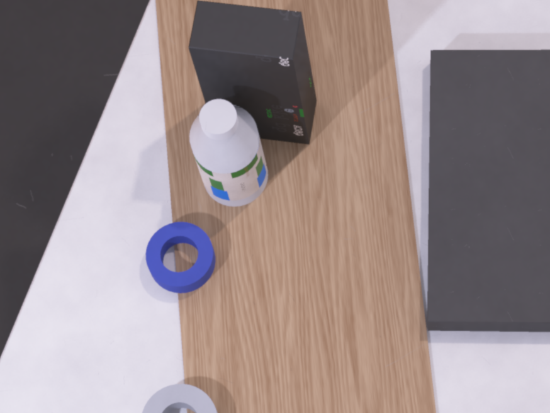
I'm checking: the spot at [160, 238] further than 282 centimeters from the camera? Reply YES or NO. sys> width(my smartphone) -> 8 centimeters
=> NO
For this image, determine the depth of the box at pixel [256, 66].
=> 164 centimeters
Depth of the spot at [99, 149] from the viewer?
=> 181 centimeters
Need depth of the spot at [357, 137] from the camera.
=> 179 centimeters
